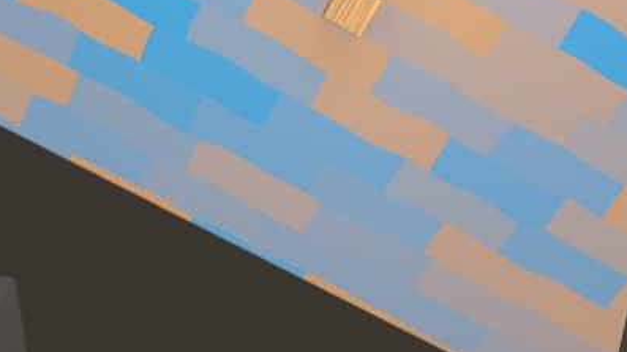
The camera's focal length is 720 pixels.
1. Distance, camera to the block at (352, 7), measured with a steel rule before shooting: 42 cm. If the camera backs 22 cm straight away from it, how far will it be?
64 cm
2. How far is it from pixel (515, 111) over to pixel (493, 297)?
13.8 cm
